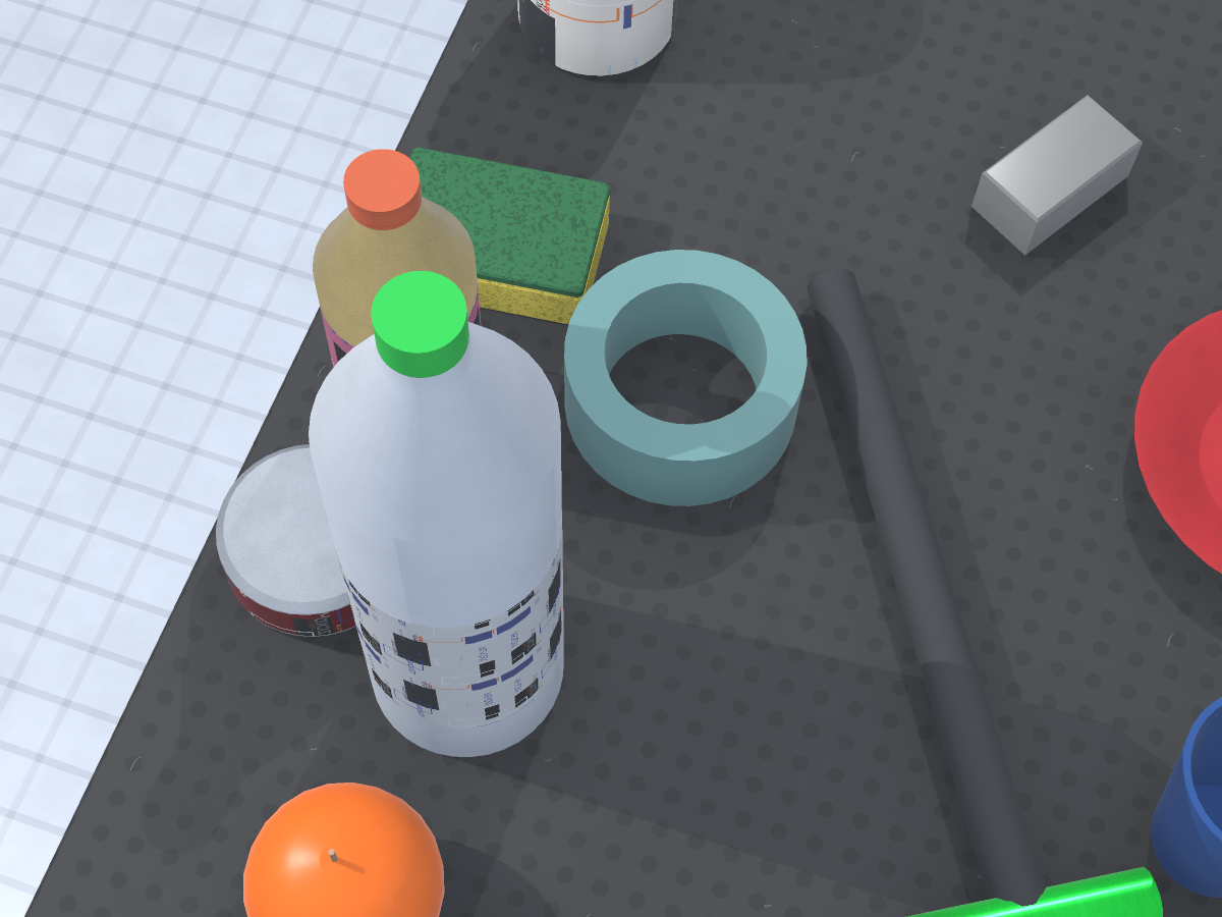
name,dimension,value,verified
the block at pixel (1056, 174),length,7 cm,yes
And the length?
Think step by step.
Real size ≈ 7.0 cm, as given
There's nothing to calculate: the length is 7.0 cm.
